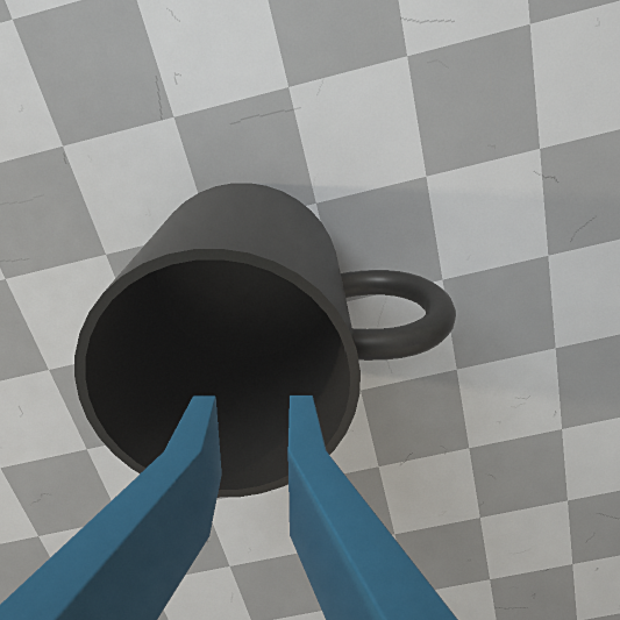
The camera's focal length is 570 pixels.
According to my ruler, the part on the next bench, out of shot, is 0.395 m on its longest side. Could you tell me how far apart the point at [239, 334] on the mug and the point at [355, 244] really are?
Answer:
Approx. 0.065 m.
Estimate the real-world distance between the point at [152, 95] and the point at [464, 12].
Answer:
Approx. 0.121 m.
